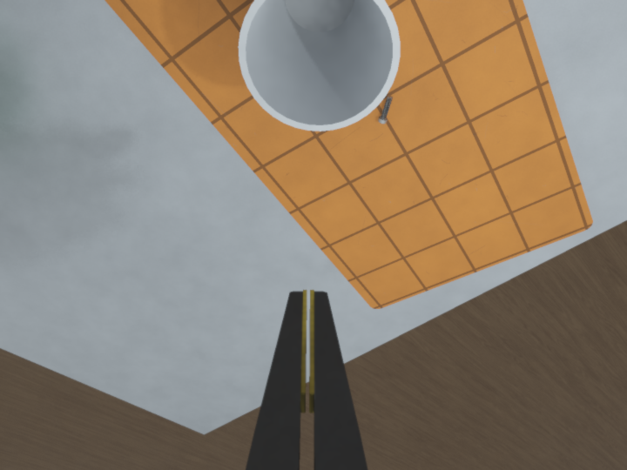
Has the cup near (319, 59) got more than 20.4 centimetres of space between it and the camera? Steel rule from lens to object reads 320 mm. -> Yes
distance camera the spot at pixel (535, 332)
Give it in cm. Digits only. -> 201.4
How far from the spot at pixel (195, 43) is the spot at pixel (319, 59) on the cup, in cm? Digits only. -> 11
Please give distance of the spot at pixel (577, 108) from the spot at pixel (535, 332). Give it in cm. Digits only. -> 186.5
